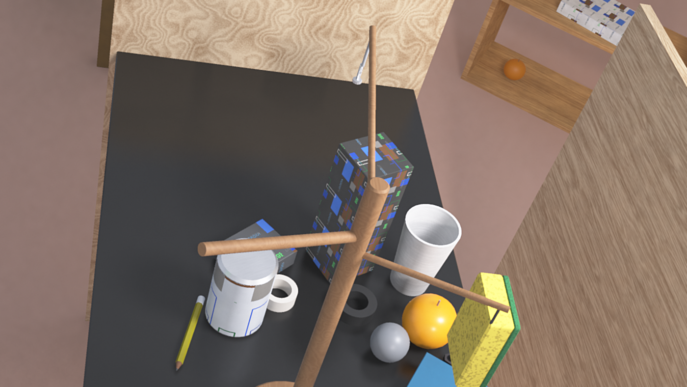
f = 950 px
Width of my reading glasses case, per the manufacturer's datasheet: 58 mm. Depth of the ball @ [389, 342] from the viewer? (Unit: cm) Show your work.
Real size ≈ 4.9 cm
Endpoints: (370, 342), (409, 342)
Apparent size = 409 − 370 = 39 px
Depth = focal length × real size / apparent size = 950 × 4.9 / 39 = 119.4 cm
